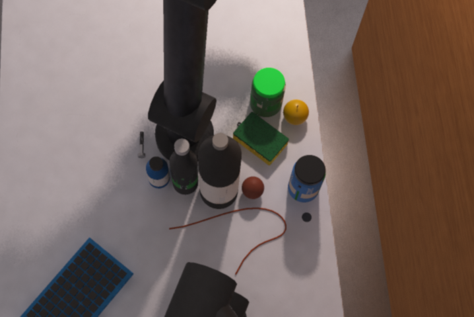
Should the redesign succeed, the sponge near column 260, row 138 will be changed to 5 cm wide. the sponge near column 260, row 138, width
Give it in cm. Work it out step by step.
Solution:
Distance from the camera ≈ 173.6 cm
Edges: (251, 151), (270, 125)
Apparent span = sqrt((270 - 251)^2 + (151 - 125)^2) = 32 px
Focal length ≈ 750 px
Real span = distance from the camera * apparent span / focal length = 173.6 * 32 / 750 = 7.4 cm
